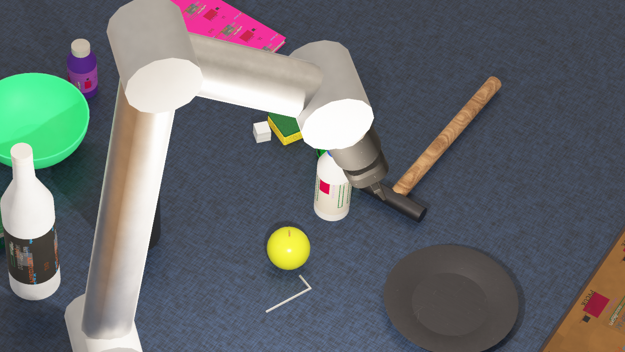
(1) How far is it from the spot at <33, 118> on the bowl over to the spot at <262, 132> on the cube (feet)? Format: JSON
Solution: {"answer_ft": 1.2}
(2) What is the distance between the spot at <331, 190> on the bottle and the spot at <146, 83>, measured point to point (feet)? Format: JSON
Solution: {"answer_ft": 2.5}
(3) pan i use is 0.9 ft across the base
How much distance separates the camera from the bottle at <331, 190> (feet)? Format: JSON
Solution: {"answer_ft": 9.3}
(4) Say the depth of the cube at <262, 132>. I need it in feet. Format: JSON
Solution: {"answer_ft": 9.7}
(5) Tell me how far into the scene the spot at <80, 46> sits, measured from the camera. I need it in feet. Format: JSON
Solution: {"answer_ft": 9.7}
